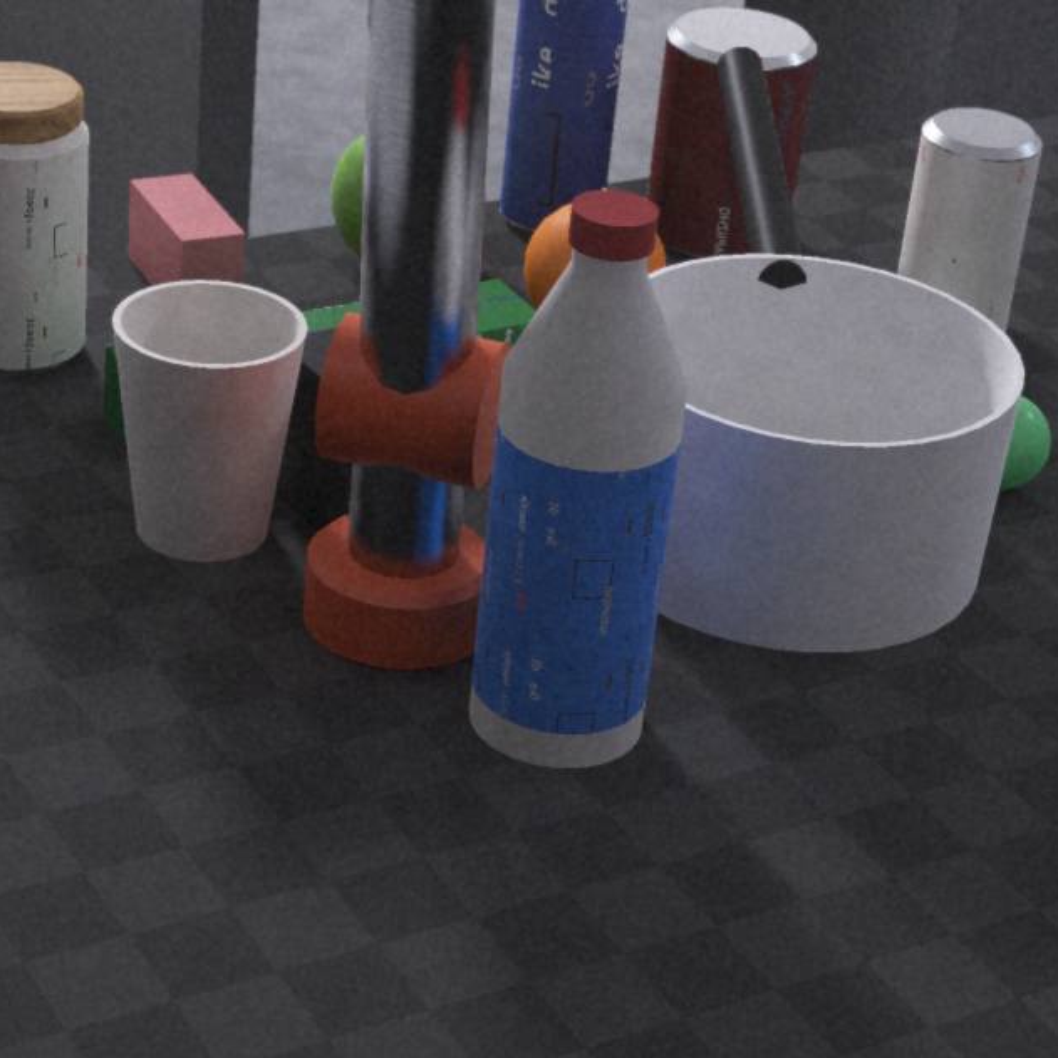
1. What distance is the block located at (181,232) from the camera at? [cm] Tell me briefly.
136.1 cm, roughly.
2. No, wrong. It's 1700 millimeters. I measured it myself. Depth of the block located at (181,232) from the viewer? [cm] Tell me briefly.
Depth: 170 cm.
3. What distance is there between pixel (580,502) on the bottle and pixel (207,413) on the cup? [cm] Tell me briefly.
It comes to 23.4 cm.
